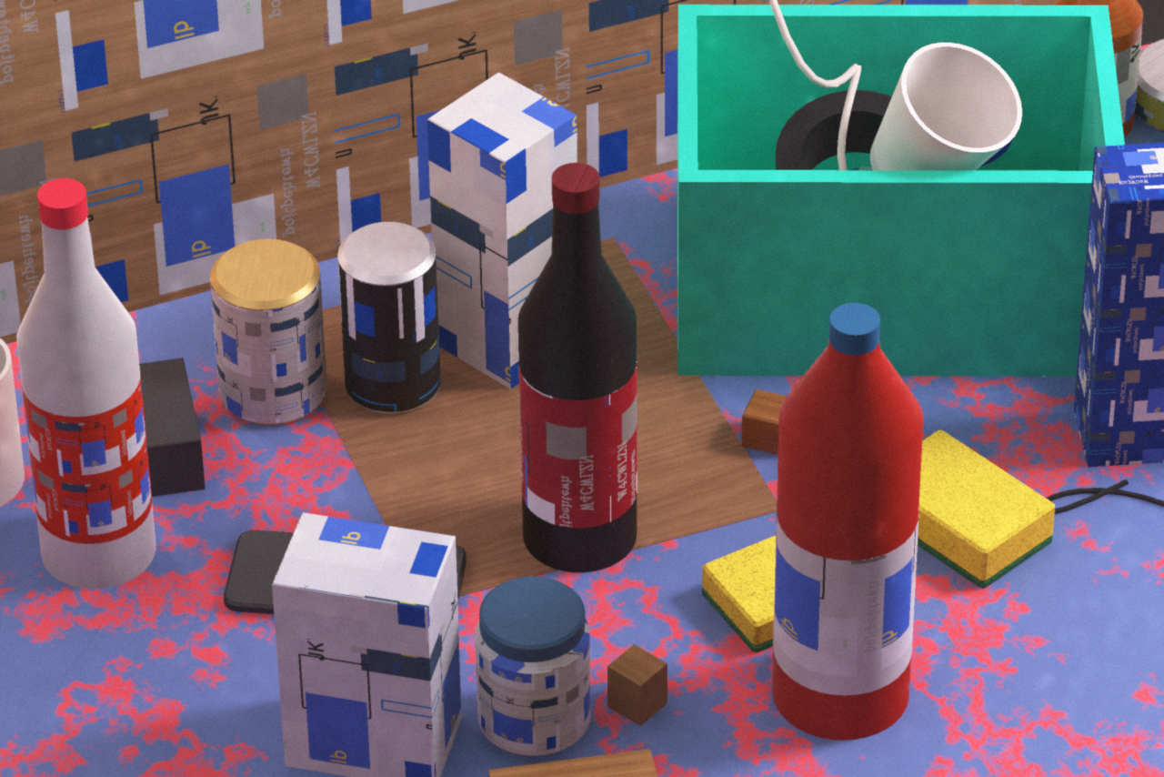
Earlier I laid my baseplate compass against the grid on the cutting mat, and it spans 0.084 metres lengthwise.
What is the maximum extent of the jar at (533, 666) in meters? 0.11 metres
